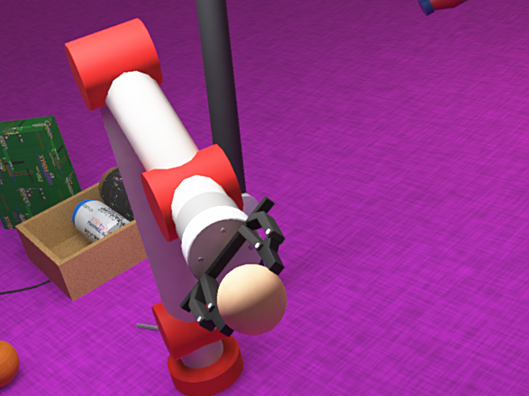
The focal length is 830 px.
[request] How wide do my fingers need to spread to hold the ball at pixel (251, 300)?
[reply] 2.2 inches
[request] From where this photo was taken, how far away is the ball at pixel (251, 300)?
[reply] The ball at pixel (251, 300) sits about 25.8 inches away.
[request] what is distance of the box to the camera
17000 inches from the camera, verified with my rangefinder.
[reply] Roughly 63 inches. The 17000 inches figure must have the wrong number or unit.
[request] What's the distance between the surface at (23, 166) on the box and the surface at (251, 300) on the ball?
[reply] Around 40.4 inches.
